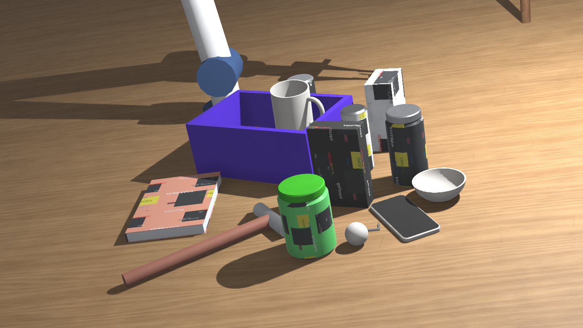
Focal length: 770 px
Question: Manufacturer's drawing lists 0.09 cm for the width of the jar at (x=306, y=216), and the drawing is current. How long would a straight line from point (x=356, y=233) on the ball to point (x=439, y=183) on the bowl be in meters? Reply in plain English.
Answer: Around 0.24 meters, point to point.

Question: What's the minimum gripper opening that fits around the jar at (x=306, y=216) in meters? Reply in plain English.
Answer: About 0.09 meters, going by the photo. Is 0.09 cm a typo?

